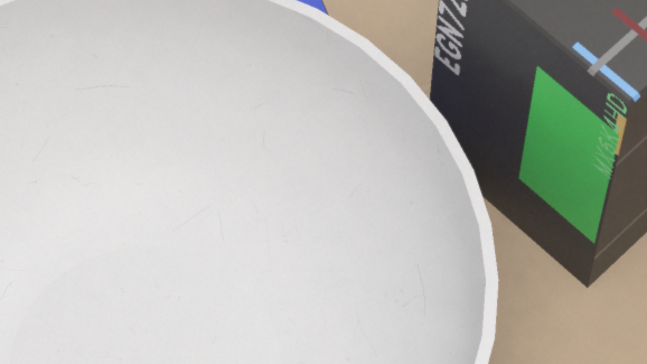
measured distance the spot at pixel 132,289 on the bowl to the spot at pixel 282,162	5 centimeters
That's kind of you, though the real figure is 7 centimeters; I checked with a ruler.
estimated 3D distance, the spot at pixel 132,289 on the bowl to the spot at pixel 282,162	7 centimeters
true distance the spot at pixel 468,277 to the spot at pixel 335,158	8 centimeters
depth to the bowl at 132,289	93 centimeters
